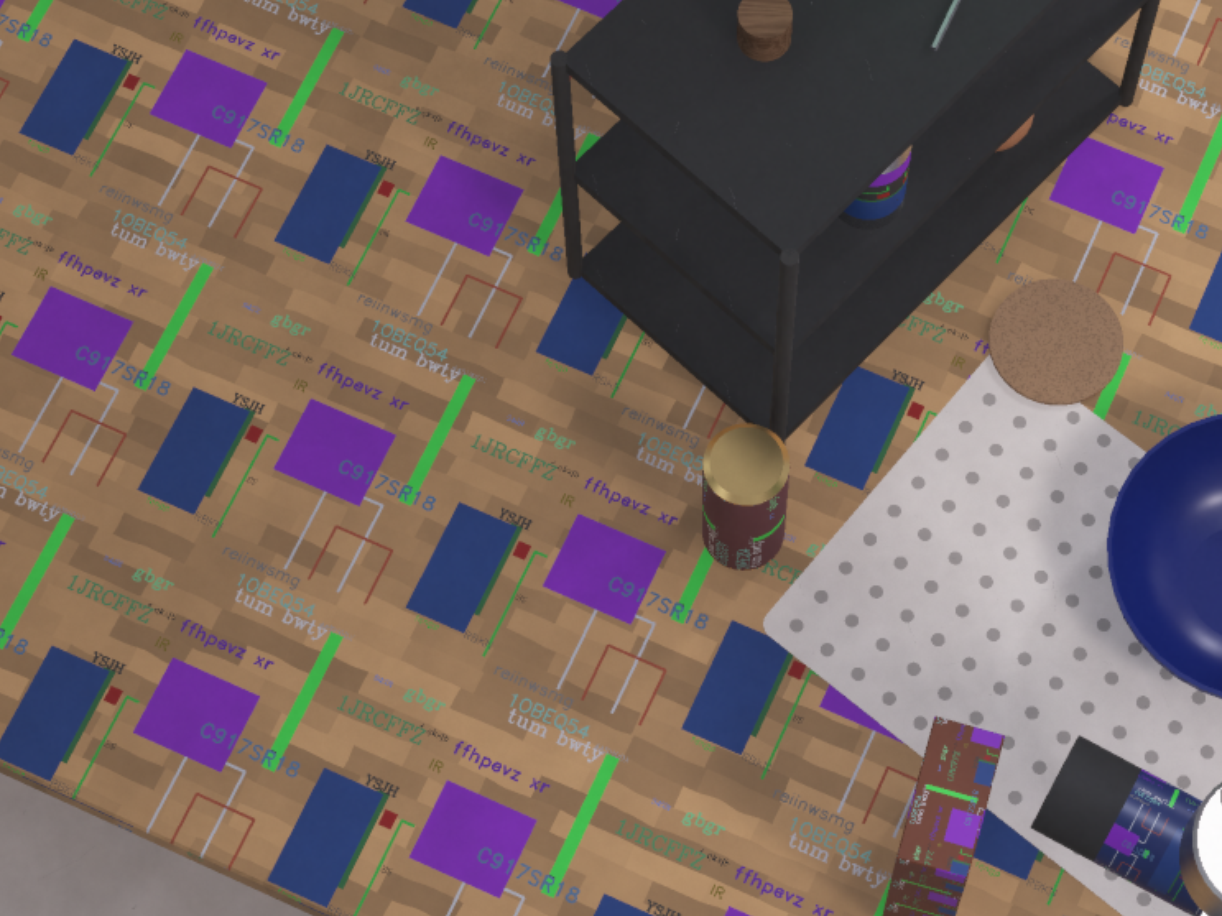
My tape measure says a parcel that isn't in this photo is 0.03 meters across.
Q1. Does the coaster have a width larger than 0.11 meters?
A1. nope

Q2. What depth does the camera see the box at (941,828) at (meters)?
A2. 1.95

